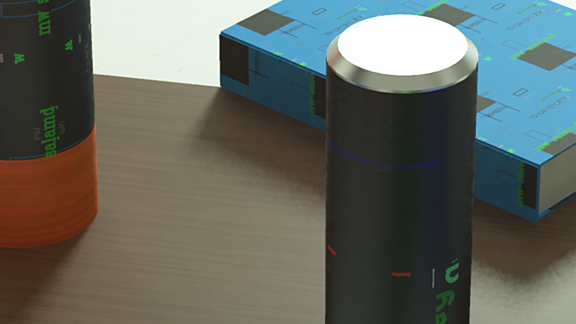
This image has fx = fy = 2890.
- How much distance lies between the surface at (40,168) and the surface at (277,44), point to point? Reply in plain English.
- Roughly 152mm in a straight line.
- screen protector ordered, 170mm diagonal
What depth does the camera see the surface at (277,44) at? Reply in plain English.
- Roughly 1241mm.
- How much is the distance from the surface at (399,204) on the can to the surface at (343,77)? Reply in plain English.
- Roughly 50mm in a straight line.
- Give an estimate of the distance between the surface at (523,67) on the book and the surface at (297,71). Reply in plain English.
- It's about 95mm.
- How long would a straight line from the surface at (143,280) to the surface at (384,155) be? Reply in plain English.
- About 161mm apart.
